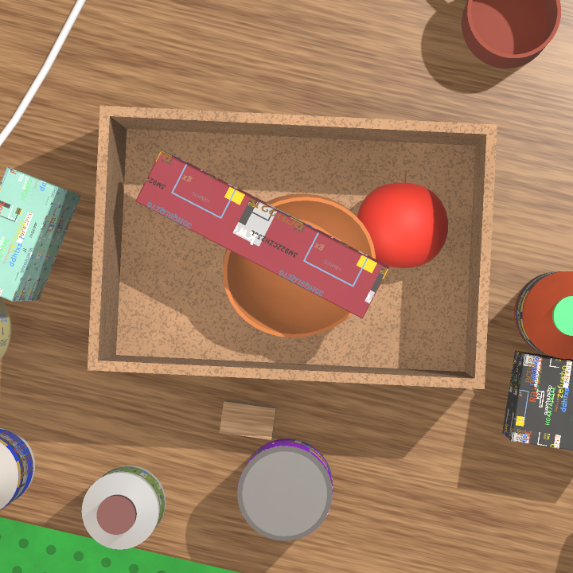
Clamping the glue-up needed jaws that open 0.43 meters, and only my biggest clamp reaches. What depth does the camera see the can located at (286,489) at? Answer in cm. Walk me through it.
True size ≈ 7.4 cm
Edges: (237, 489), (332, 489)
Size in the image = 332 − 237 = 95 px
Focal length ≈ 2720 px
Distance from the camera = focal length × true size / size in the image = 2720 × 7.4 / 95 = 211.9 cm
